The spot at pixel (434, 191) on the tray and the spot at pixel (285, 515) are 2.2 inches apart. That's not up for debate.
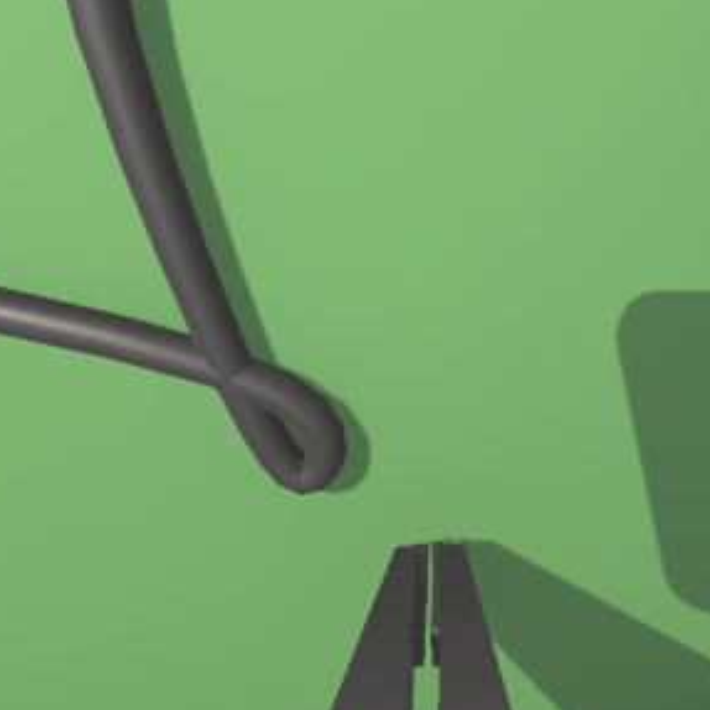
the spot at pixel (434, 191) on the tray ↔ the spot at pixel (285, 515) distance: 2.2 inches
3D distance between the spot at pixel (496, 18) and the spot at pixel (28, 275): 2.5 inches
